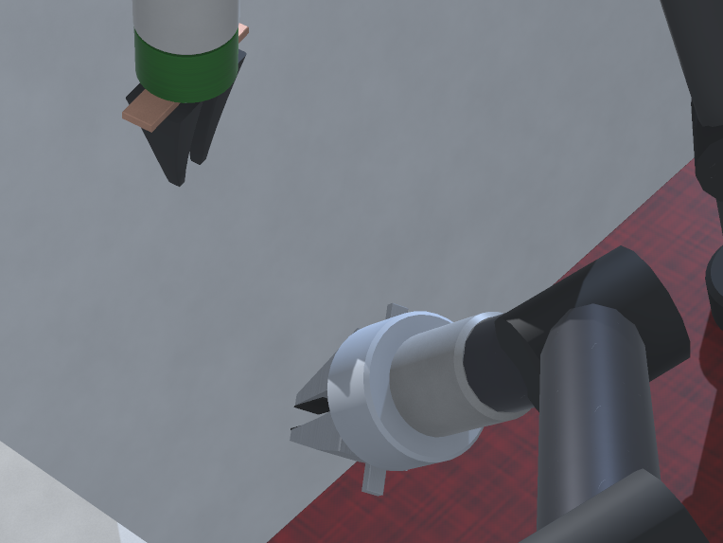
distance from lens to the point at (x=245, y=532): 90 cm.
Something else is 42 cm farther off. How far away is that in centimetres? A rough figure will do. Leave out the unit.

132

